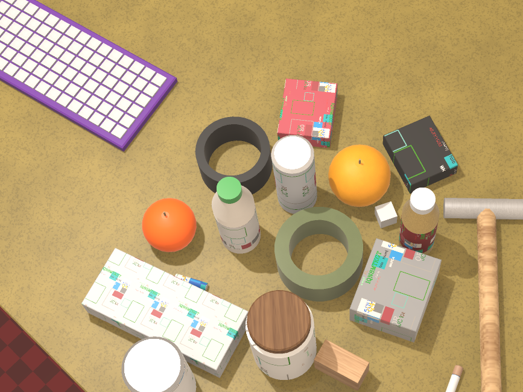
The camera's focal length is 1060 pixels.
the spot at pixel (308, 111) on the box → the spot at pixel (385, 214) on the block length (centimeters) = 18
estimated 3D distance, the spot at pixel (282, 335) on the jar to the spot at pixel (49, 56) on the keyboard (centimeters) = 57
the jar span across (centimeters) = 8
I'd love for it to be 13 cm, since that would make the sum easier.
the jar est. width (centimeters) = 8
